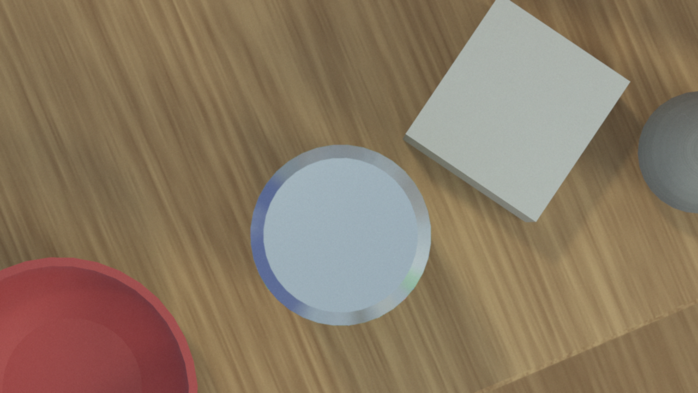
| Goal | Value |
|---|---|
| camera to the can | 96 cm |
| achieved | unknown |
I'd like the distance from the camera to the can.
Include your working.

Real span ≈ 5.3 cm
Edges: (250, 234), (430, 234)
Span in the image = 430 − 250 = 180 px
Focal length ≈ 1920 px
Depth = focal length × real span / span in the image = 1920 × 5.3 / 180 = 56.5 cm
